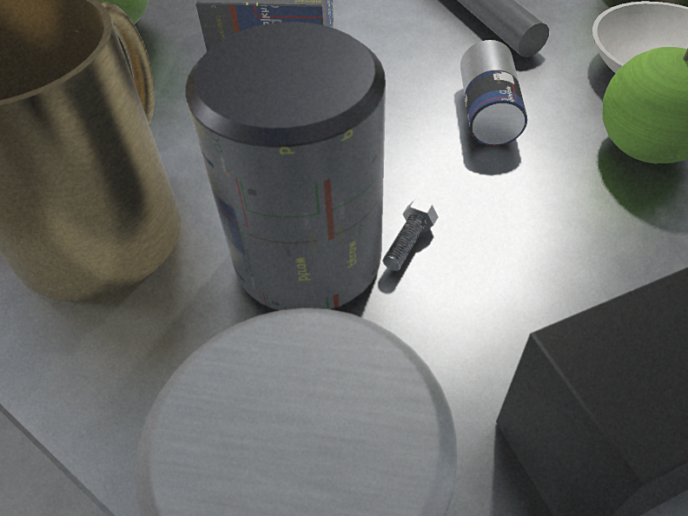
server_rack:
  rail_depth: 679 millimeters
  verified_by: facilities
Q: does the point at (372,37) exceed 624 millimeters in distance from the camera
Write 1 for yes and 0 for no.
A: 0
